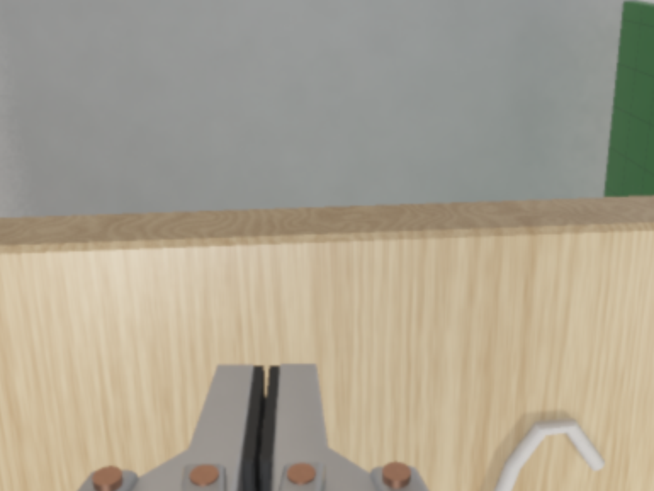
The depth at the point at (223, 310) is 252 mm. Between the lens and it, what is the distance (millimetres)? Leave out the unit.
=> 252
